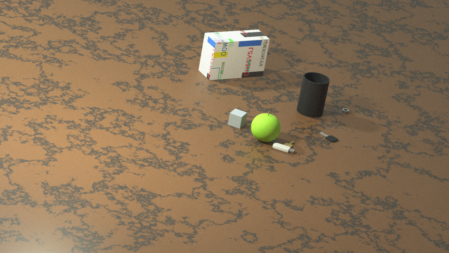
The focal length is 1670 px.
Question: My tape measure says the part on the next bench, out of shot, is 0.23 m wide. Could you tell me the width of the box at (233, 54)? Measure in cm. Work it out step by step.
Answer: Depth ≈ 425.3 cm
Edge pixels: (232, 31), (235, 78)
Span in pixels = √((235 - 232)² + (78 - 31)²) = 47 px
Physical span = depth × span in pixels / focal length = 425.3 × 47 / 1670 = 12.0 cm
